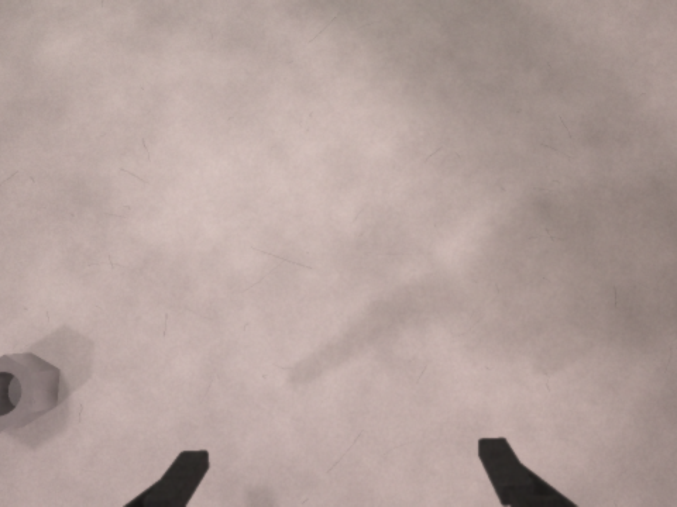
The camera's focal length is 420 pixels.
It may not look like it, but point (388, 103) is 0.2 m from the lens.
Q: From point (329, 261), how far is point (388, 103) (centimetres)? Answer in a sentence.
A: In the real scene, point (329, 261) and point (388, 103) are separated by 8.1 centimeters, point to point.
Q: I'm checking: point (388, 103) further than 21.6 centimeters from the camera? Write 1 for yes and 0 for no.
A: 0
